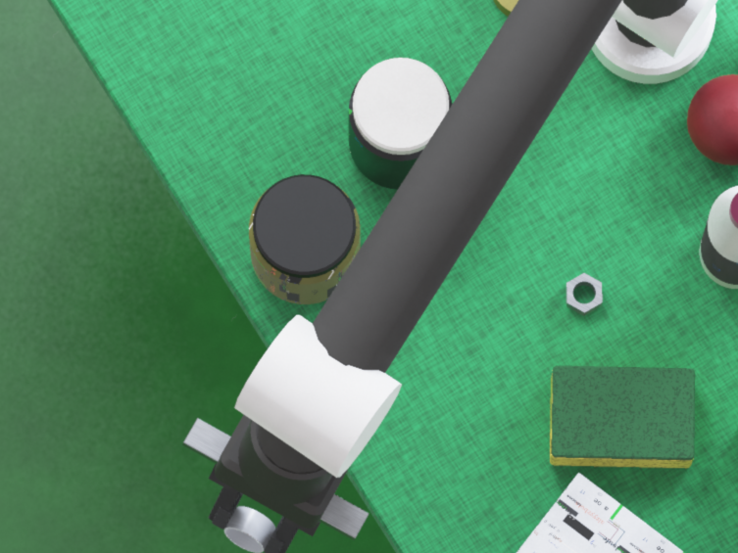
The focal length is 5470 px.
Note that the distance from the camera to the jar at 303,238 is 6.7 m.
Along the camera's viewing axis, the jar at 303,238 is 6.7 m out.
